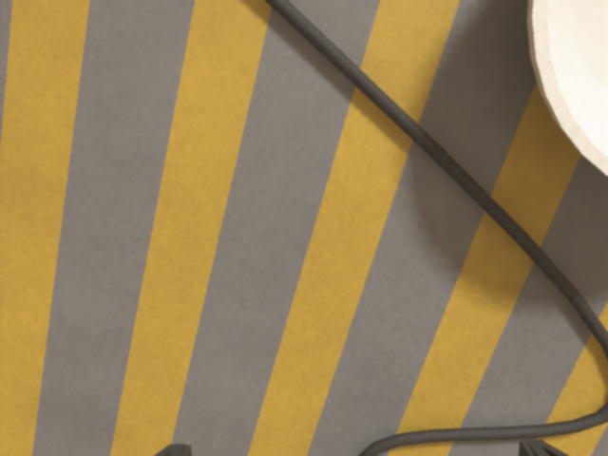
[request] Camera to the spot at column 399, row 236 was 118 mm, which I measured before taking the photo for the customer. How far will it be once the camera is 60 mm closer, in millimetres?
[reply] 58 mm
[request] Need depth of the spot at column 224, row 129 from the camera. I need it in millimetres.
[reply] About 111 mm
